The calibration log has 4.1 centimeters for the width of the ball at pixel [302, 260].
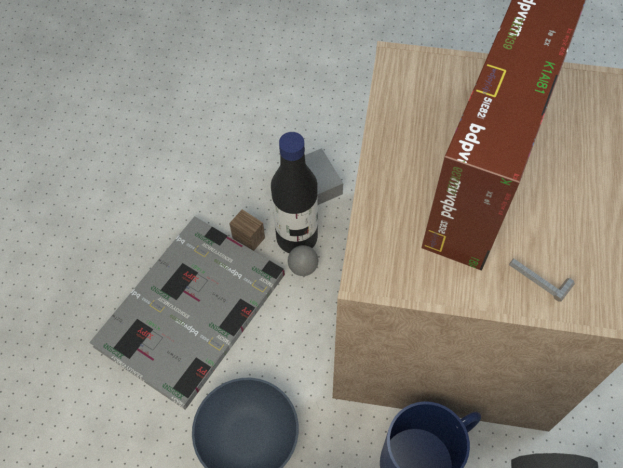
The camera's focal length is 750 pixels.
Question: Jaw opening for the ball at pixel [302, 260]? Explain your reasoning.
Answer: True size = 4.1 cm, as given
No estimate is needed, so the answer is 4.1 cm.
